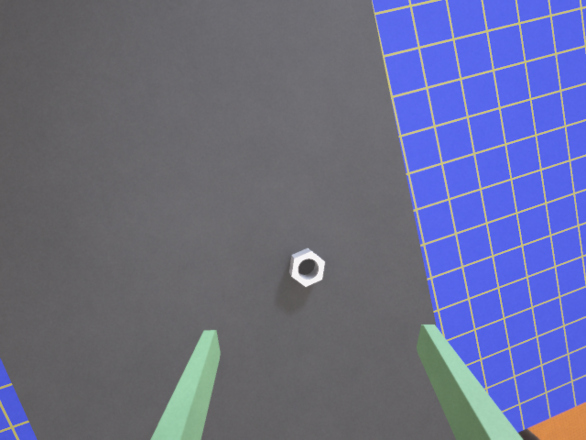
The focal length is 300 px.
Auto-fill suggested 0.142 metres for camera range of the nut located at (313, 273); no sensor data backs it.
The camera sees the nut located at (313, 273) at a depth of 0.158 metres.
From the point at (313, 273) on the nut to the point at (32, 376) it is 0.144 metres.
